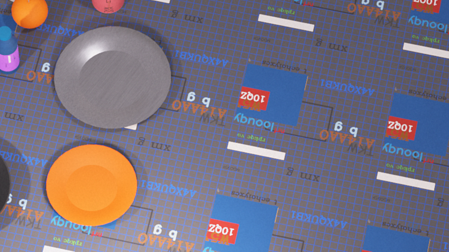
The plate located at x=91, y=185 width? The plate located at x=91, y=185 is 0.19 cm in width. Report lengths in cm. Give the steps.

0.19 cm can't be right, so I'll go by the picture.
Depth ≈ 488.5 cm
Edges: (46, 185), (136, 185)
Size in the image = 136 - 46 = 90 px
Focal length ≈ 2260 px
Physical size = depth · size in the image / focal length = 488.5 · 90 / 2260 = 19.5 cm
